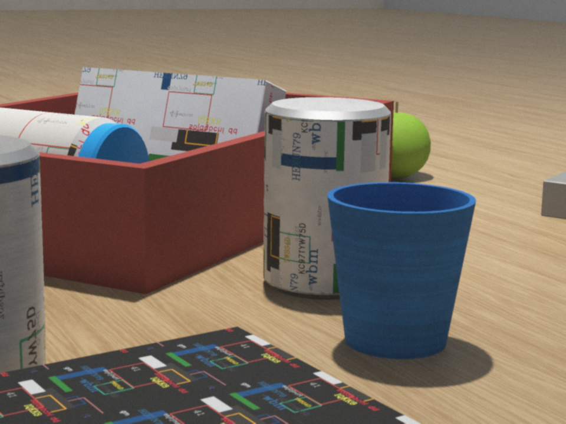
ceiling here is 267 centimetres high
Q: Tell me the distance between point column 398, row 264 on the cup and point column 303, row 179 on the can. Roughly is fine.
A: 11 centimetres
